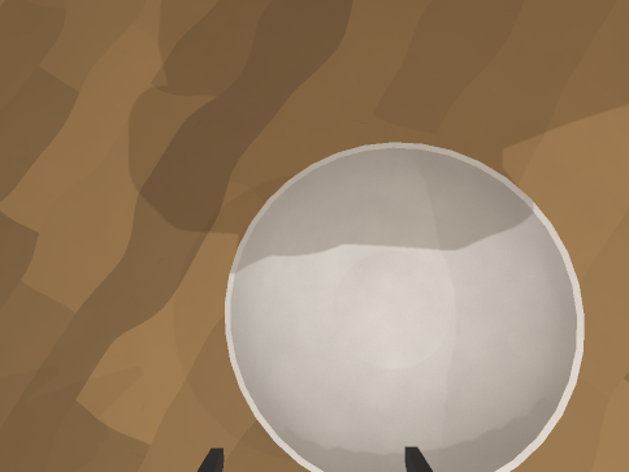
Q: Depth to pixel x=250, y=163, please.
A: ~284 millimetres
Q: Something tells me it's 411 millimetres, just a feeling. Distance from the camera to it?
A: ~284 millimetres
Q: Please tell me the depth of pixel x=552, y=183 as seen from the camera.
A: ~250 millimetres
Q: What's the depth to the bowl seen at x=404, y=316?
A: ~248 millimetres
